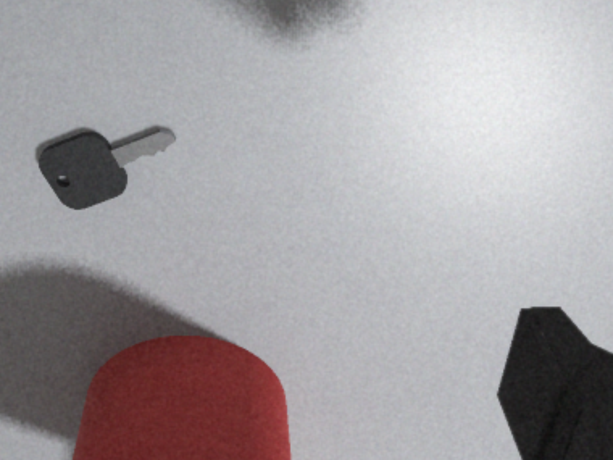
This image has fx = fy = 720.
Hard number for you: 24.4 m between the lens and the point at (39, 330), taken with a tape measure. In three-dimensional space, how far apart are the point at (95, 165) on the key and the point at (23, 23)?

They're about 4.4 cm apart.

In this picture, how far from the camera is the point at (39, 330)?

It looks closer to 24.4 cm, so I'd double-check that 24.4 m.

